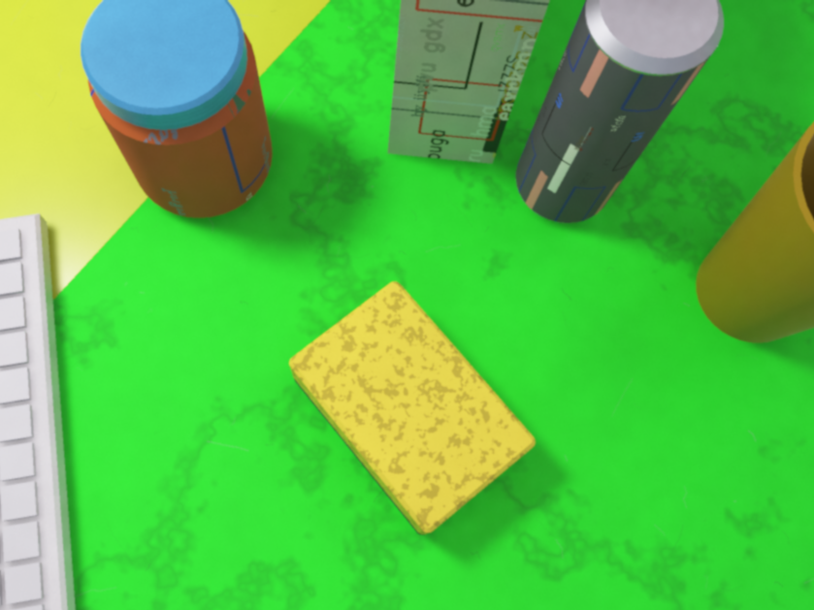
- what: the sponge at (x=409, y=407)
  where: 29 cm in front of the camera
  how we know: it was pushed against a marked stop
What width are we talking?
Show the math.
Distance = 29.0 cm (as stated)
Edge pixels: (352, 452), (464, 359)
Apparent size = sqrt((464 - 352)^2 + (452 - 359)^2) = 146 px
Focal length ≈ 740 px
True size = distance * apparent size / focal length = 29.0 * 146 / 740 = 5.7 cm
